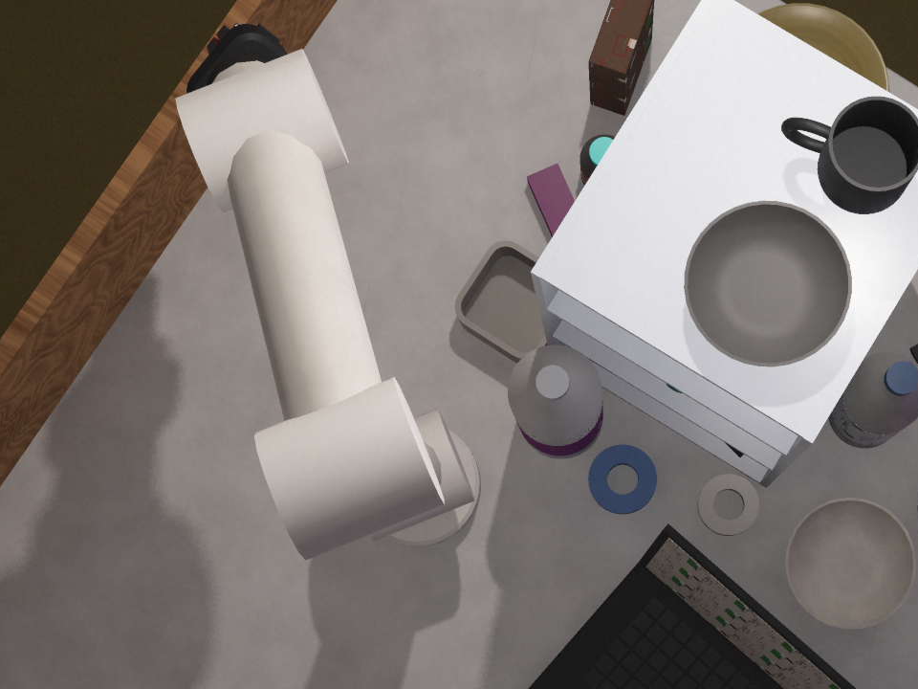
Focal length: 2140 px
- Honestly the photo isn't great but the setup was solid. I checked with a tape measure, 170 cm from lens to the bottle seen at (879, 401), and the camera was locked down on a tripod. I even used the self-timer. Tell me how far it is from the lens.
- It's 170 cm.
